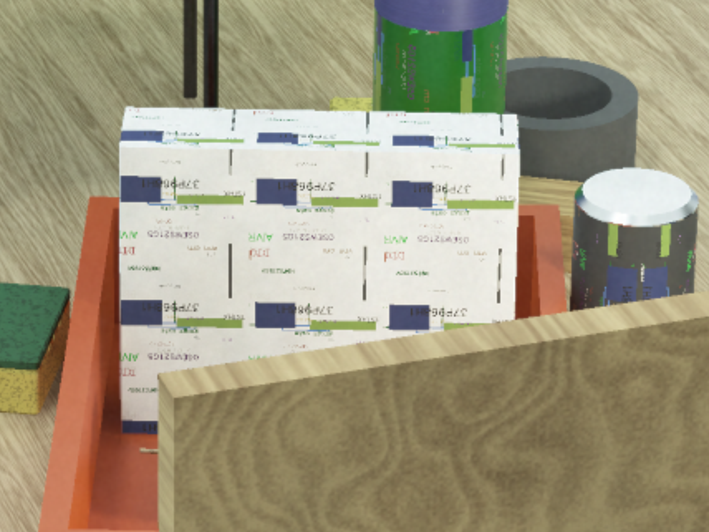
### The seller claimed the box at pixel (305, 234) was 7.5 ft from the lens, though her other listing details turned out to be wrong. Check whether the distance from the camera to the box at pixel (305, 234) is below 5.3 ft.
no

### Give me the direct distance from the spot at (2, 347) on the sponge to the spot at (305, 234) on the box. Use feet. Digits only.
0.6

